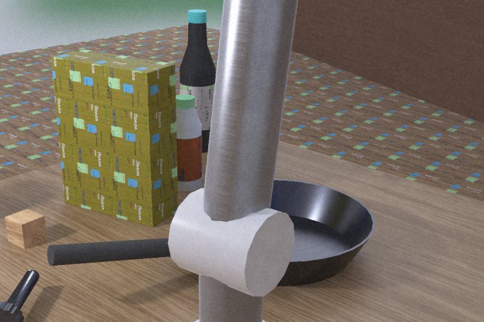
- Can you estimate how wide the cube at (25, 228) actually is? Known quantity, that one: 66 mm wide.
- 66 mm.
